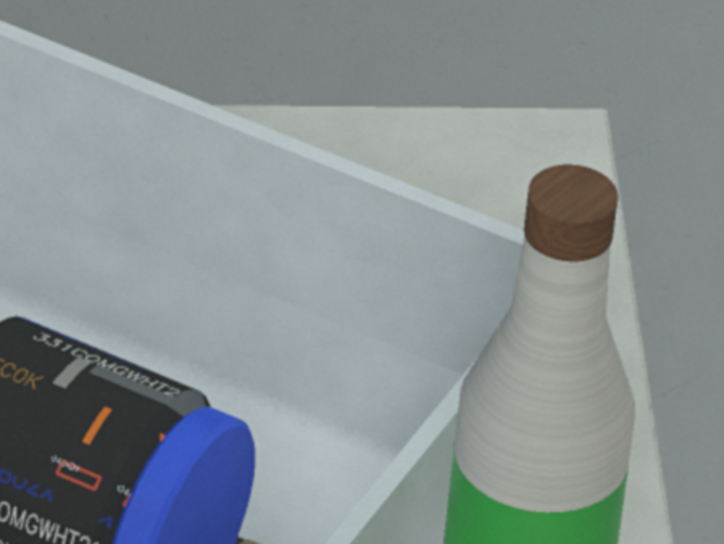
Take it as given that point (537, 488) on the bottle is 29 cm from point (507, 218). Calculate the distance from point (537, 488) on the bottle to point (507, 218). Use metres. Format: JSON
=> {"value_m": 0.29}
